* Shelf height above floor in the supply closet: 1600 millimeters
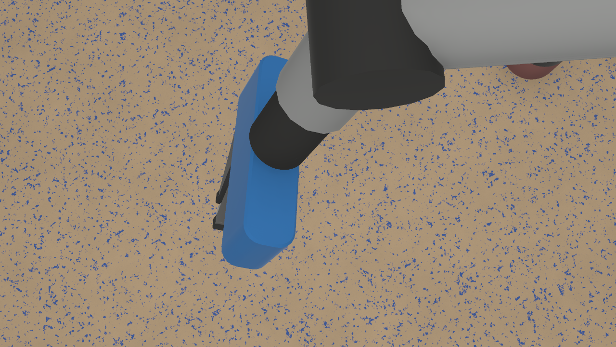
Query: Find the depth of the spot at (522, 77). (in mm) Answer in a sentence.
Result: The distance between the lens and the spot at (522, 77) is 671 millimeters.
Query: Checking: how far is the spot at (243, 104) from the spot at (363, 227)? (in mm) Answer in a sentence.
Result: Measured in 3D, the distance from the spot at (243, 104) to the spot at (363, 227) is 239 millimeters.
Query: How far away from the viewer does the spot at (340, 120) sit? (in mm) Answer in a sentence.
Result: The distance from the camera to the spot at (340, 120) is 348 millimeters.
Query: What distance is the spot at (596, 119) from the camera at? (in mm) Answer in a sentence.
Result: The z-distance from the camera to the spot at (596, 119) is 663 millimeters.
